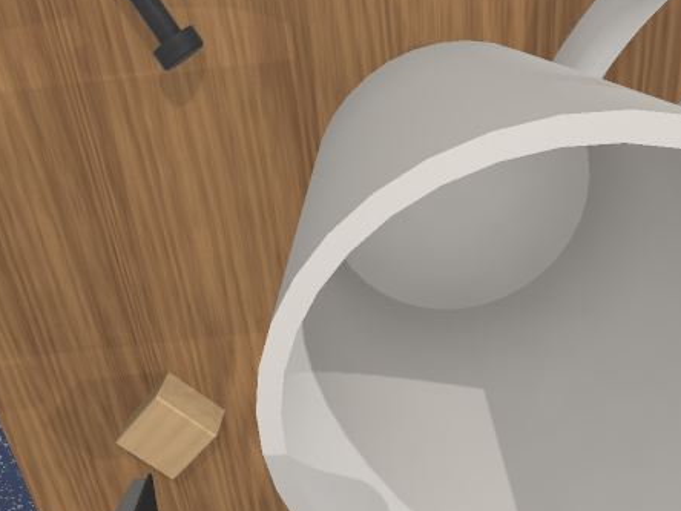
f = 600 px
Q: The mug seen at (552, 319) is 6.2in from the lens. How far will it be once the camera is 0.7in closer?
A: 5.5in
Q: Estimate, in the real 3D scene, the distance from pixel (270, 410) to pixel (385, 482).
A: about 1.6in
